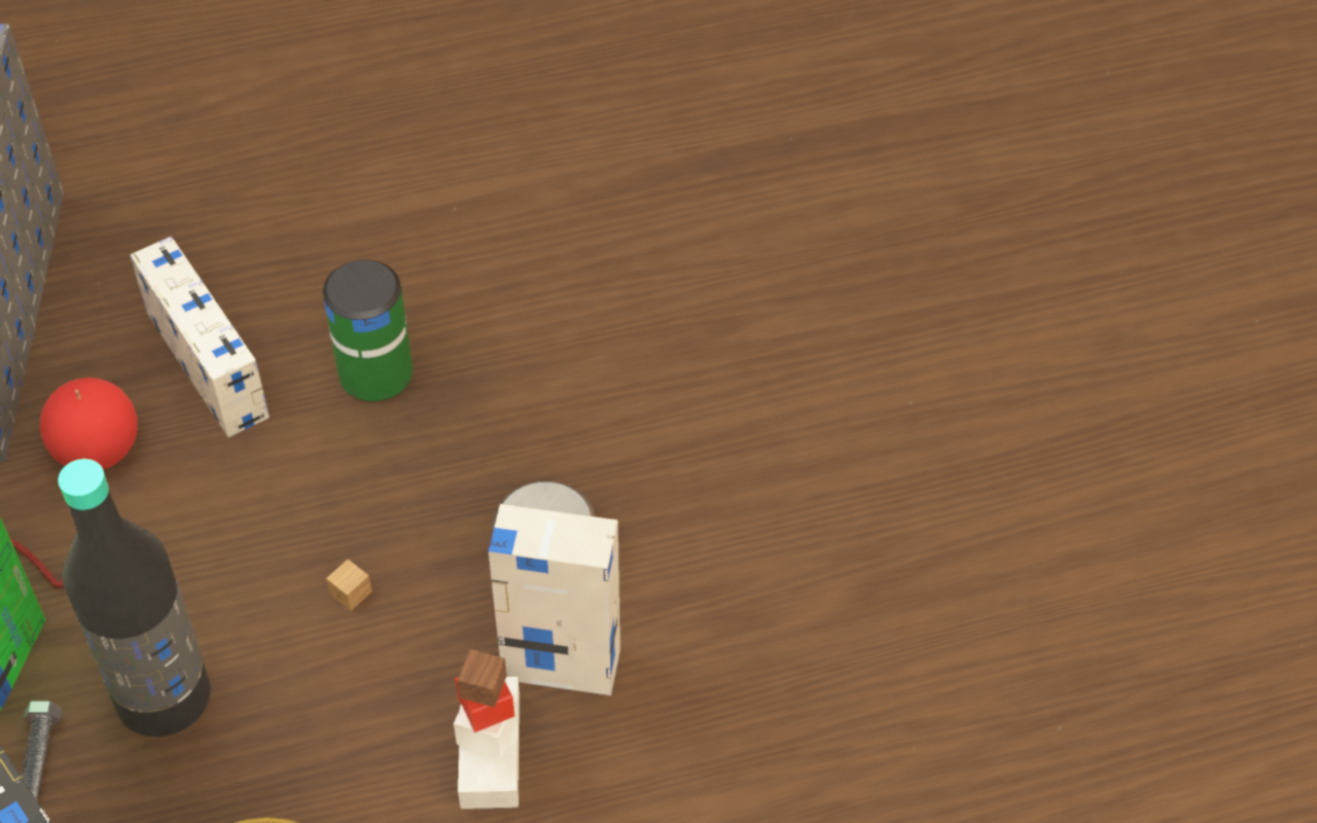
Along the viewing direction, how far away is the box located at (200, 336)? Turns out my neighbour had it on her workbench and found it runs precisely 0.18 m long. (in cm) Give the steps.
Actual size = 18.0 cm (as stated)
Edges: (144, 249), (257, 422)
Size in pixels = √((257 - 144)² + (422 - 249)²) = 207 px
Focal length ≈ 2080 px
Distance = focal length × actual size / size in pixels = 2080 × 18.0 / 207 = 180.9 cm
